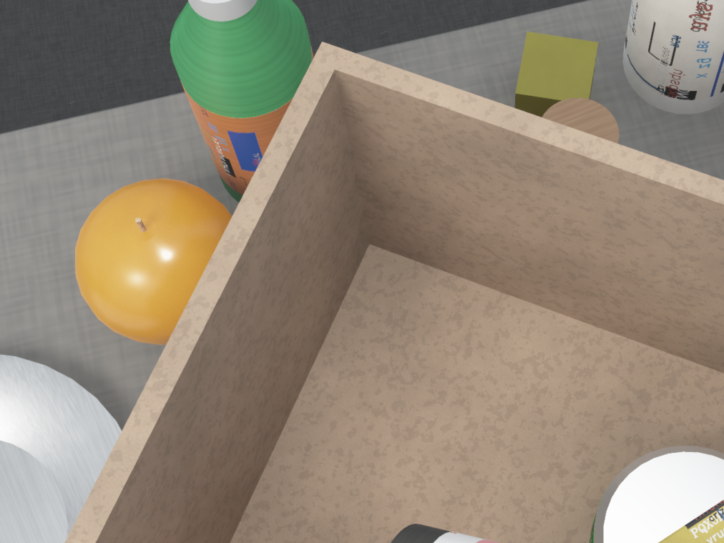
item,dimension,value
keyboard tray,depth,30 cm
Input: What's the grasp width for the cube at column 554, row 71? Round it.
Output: Something like 4 cm.
